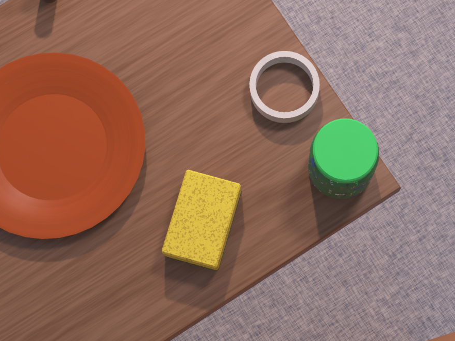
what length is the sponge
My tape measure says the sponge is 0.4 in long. Roughly 0.4 feet. The 0.4 in figure must have the wrong number or unit.
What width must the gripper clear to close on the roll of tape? 0.3 feet
